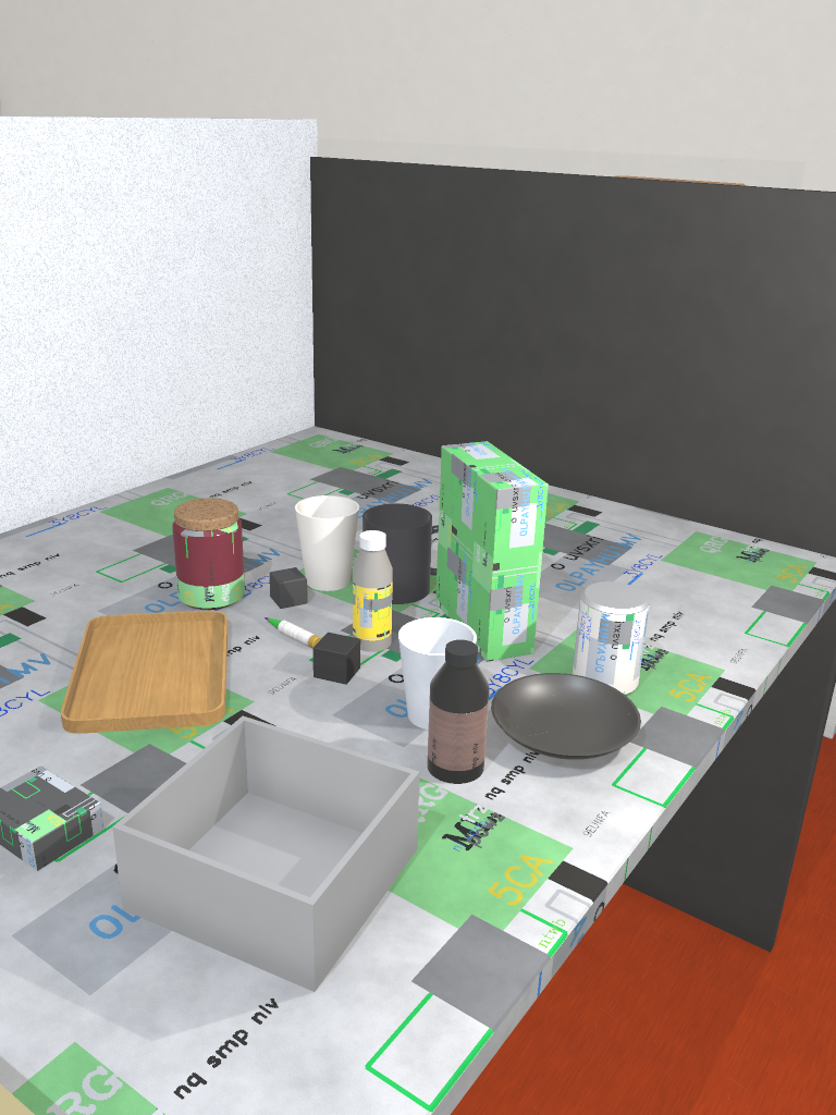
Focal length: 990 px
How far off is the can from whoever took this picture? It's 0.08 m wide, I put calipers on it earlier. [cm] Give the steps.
Actual size = 8.0 cm (given)
Endpoints: (577, 632), (643, 641)
Apparent size = sqrt((643 - 577)^2 + (641 - 632)^2) = 67 px
Depth = focal length * actual size / apparent size = 990 * 8.0 / 67 = 118.2 cm
